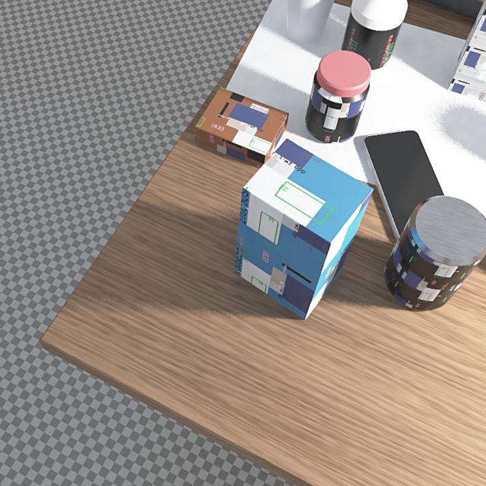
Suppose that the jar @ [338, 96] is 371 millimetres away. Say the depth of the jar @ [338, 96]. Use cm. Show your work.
Distance: about 37.1 cm (your figure)
No estimate is needed, so the answer is 37.1 cm.
